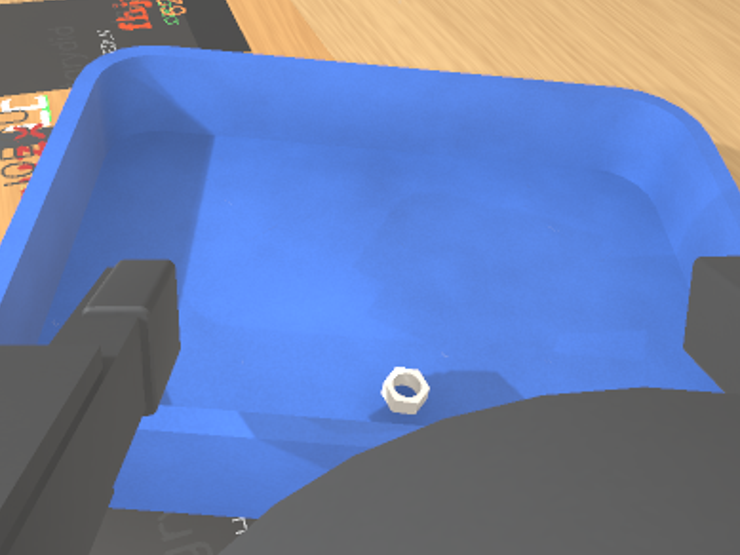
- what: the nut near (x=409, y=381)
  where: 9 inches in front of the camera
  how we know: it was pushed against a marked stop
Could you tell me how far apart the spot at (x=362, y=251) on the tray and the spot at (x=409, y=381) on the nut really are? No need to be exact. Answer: It comes to 2 inches.
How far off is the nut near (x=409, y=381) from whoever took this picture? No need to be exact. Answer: The depth is 9 inches.
